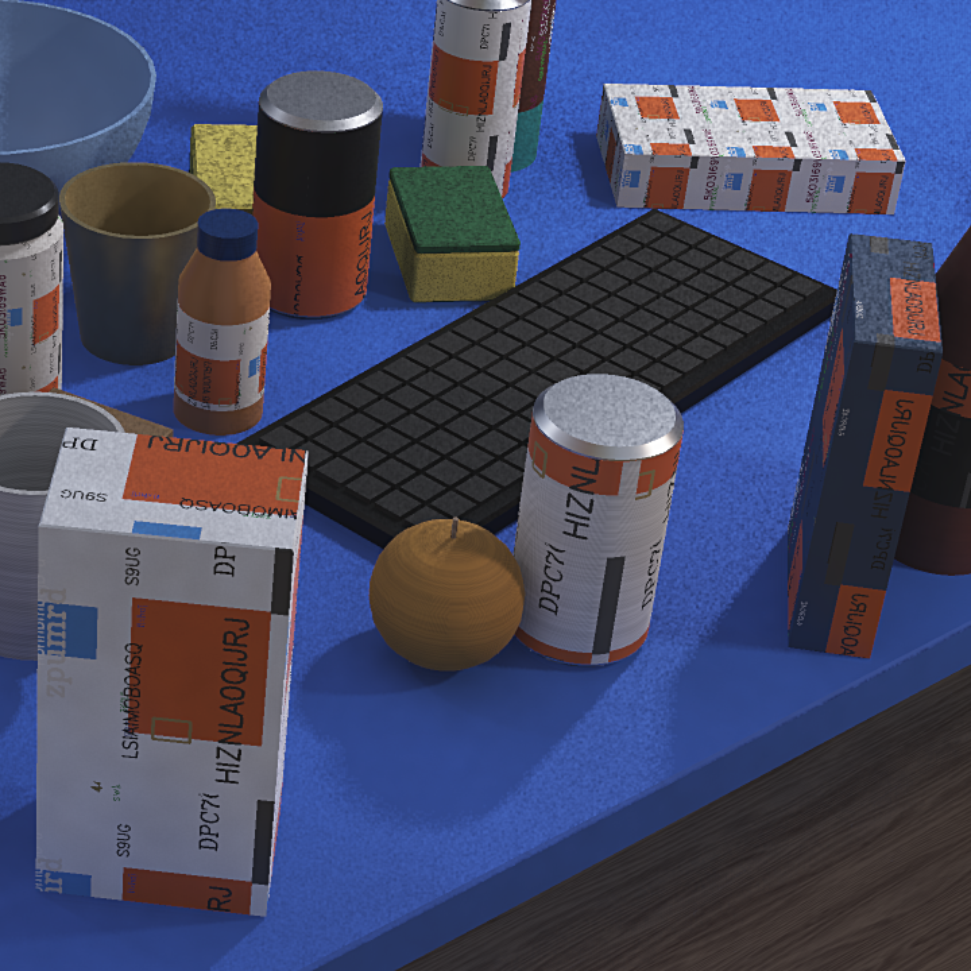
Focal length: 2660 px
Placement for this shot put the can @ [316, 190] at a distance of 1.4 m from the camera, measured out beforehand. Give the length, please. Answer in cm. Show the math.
Depth = 140.0 cm, as given
Edge pixels: (301, 319), (323, 72)
Size in the image = sqrt((323 - 301)^2 + (319 - 72)^2) = 248 px
Real size = depth * size in the image / focal length = 140.0 * 248 / 2660 = 13.1 cm
